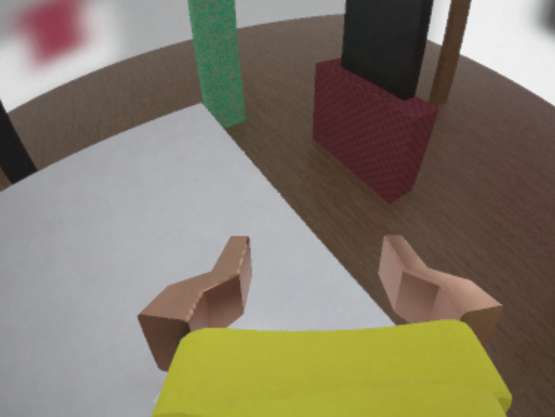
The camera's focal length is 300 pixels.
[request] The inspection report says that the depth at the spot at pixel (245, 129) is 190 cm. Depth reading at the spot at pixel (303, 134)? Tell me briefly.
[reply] 184.1 cm from the camera.
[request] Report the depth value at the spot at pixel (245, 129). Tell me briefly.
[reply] I'll go with the given 190 cm.
